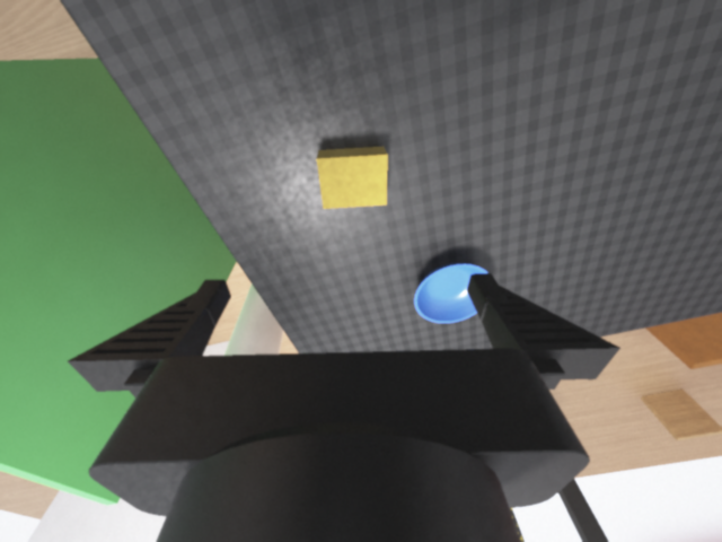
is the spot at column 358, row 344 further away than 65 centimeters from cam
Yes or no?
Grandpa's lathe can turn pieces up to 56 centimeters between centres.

no

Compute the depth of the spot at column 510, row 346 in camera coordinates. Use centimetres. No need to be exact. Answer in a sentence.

The camera is 9 centimeters from the spot at column 510, row 346.

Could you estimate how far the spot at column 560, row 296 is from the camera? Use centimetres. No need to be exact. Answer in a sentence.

It's about 39 centimeters away.

